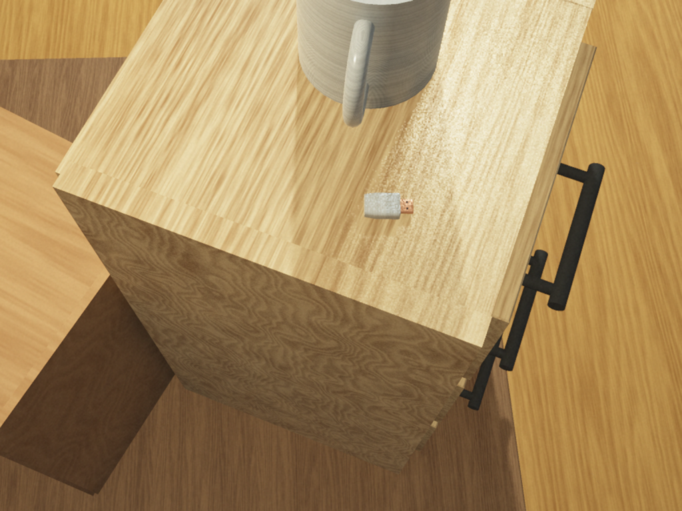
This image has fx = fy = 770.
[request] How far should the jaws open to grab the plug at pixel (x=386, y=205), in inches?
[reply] Approximately 0.5 inches.
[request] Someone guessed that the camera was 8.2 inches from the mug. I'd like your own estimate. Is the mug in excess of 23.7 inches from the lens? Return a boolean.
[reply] False
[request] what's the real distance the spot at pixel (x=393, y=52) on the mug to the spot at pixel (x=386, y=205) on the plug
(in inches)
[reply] Approximately 3 inches.
